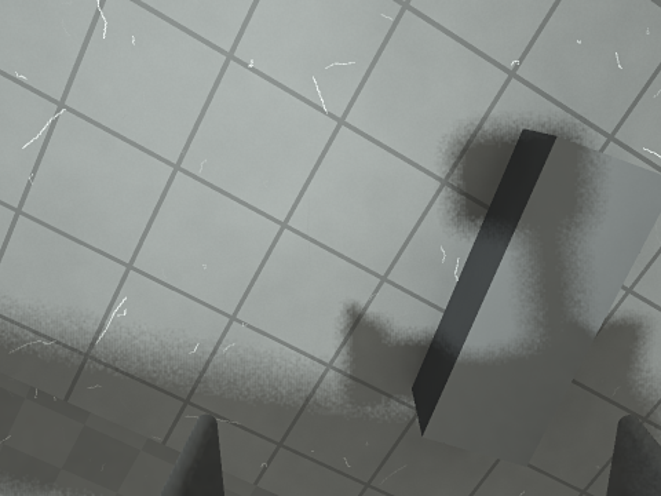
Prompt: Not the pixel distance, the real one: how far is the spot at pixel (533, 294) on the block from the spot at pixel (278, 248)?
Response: ~10 cm

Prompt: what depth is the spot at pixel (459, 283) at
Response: ~21.3 cm

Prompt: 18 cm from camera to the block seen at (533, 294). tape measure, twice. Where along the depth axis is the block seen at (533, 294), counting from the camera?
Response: 18 cm

